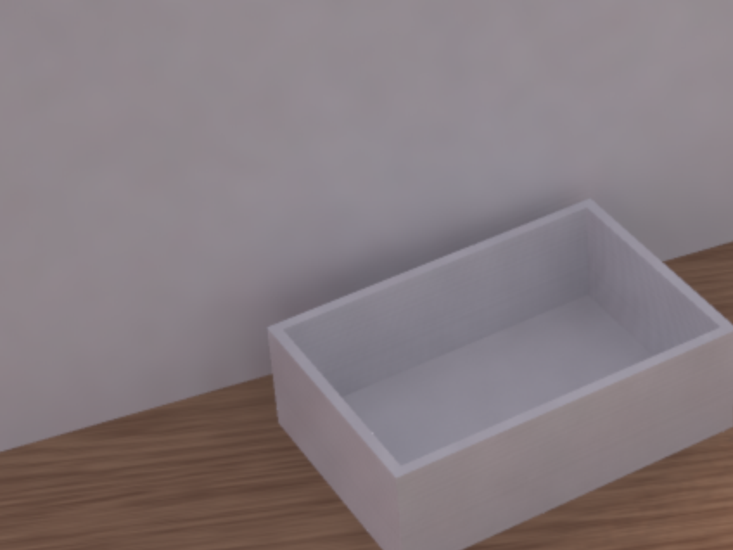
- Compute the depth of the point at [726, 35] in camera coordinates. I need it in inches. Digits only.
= 27.9
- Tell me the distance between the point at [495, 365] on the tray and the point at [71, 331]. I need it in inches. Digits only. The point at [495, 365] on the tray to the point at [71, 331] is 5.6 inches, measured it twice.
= 5.6
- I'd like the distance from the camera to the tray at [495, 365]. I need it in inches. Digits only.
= 30.6
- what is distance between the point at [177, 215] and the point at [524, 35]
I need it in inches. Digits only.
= 4.9
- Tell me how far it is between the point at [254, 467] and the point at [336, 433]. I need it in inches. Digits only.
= 1.8
